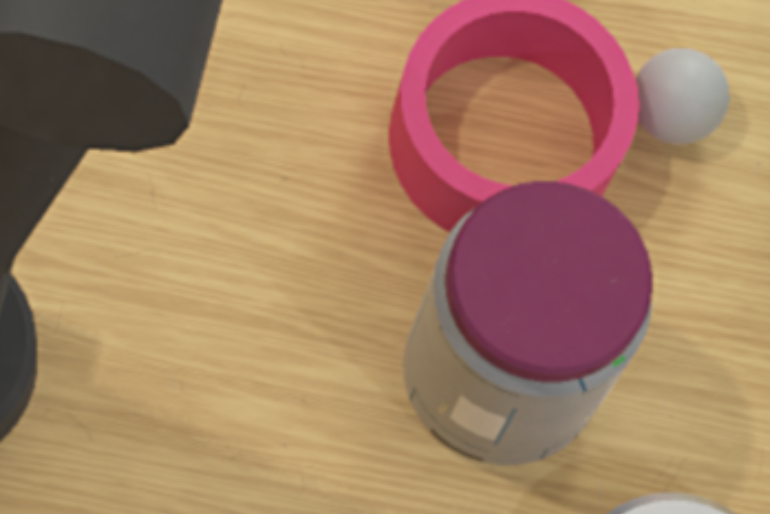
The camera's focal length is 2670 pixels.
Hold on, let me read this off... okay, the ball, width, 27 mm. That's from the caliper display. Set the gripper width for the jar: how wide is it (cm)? Roughly 5.6cm
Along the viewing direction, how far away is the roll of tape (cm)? Roughly 82.6cm
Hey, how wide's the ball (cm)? 2.7cm
